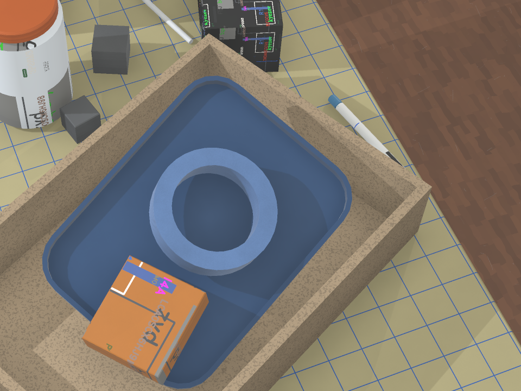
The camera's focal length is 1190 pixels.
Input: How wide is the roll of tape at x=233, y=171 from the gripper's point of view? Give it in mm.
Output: roughly 111 mm
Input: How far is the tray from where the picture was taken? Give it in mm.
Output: Roughly 1044 mm from the viewpoint.
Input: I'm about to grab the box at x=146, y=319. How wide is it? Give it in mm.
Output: roughly 77 mm
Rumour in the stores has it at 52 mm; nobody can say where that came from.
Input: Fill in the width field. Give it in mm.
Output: Probably around 77 mm.
